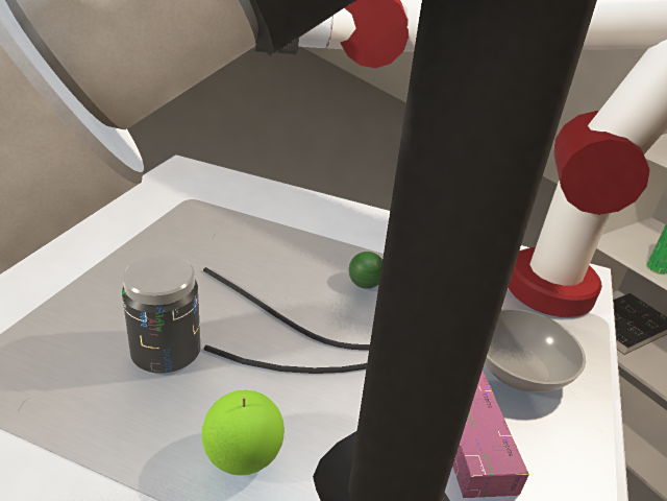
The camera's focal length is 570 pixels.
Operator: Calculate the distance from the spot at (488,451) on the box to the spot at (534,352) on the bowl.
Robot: Straight-line distance, the spot at (488,451) on the box to the spot at (534,352) on the bowl: 18.9 cm.
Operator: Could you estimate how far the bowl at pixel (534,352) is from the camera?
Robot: The bowl at pixel (534,352) is at a depth of 65.2 cm.
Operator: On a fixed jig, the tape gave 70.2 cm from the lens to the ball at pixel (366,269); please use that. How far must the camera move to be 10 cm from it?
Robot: That comes to 60.2 cm.
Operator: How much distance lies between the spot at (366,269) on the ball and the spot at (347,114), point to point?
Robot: Between the spot at (366,269) on the ball and the spot at (347,114), the distance is 320 cm.
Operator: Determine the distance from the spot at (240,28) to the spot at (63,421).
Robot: The distance from the spot at (240,28) to the spot at (63,421) is 48.3 cm.
